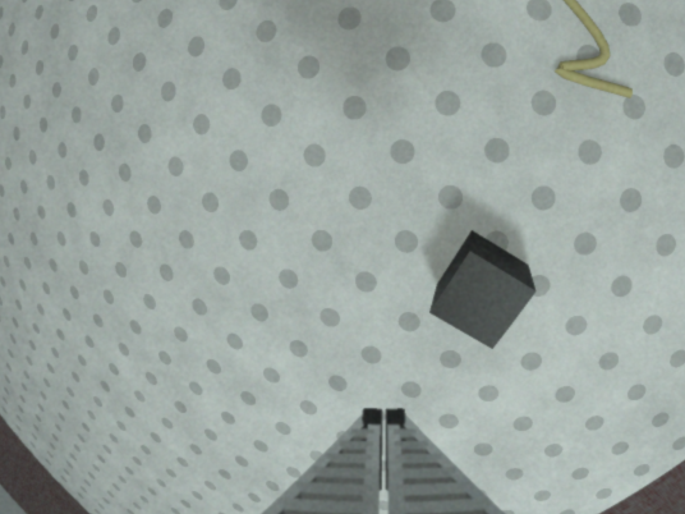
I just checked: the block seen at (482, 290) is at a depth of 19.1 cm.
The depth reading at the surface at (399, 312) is 24.7 cm.
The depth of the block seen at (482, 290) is 19.1 cm.
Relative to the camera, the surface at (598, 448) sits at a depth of 23.7 cm.
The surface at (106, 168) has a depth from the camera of 28.1 cm.
